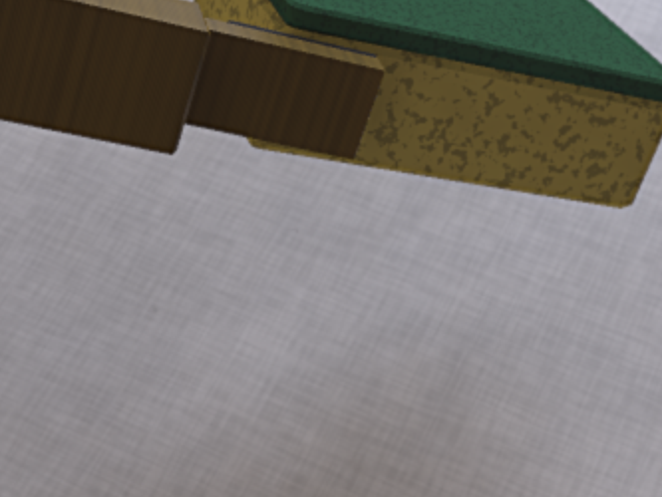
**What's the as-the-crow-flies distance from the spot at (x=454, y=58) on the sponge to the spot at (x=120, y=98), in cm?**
8.5cm

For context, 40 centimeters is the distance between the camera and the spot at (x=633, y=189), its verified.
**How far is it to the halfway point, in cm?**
20cm

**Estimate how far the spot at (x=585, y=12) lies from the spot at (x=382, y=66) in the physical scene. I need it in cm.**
8.8cm

